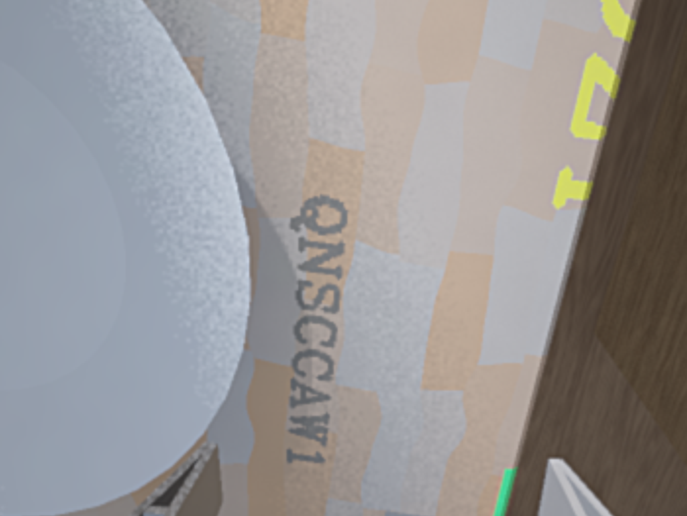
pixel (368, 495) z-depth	19.1 cm.
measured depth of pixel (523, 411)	17.5 cm.
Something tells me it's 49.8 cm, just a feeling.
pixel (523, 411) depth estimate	17.5 cm.
